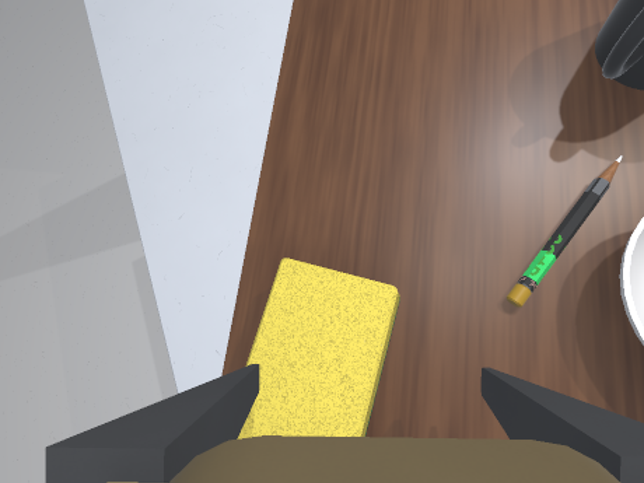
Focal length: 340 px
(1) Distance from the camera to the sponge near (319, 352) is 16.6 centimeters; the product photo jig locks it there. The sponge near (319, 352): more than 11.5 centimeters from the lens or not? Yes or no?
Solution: yes
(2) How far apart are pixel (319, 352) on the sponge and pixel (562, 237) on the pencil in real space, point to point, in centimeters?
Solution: ~14 centimeters
